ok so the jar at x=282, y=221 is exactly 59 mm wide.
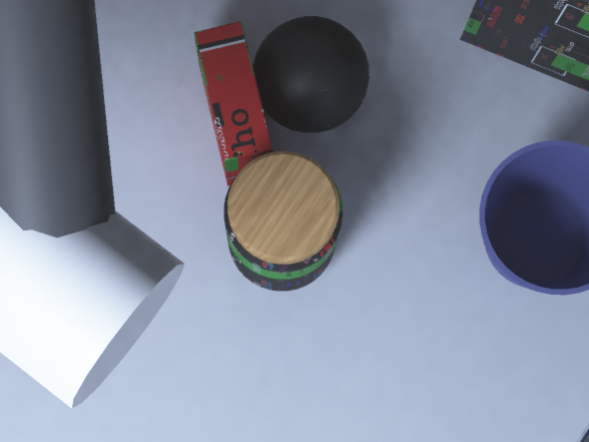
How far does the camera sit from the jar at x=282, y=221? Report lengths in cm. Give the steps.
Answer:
Physical size = 5.9 cm (from the question)
Endpoints: (224, 221), (341, 221)
Apparent size = 341 - 224 = 117 px
Focal length ≈ 1740 px
Depth = focal length * physical size / apparent size = 1740 * 5.9 / 117 = 87.7 cm
